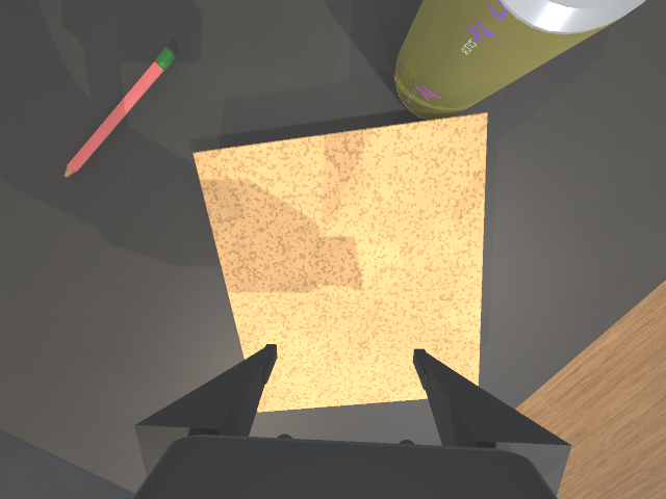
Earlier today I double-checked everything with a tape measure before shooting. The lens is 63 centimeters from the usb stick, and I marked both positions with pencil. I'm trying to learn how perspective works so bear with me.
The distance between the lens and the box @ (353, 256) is 18 centimeters.
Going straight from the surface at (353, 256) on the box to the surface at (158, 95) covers 20 centimeters.
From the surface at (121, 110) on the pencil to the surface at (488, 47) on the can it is 24 centimeters.
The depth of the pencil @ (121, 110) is 19 centimeters.
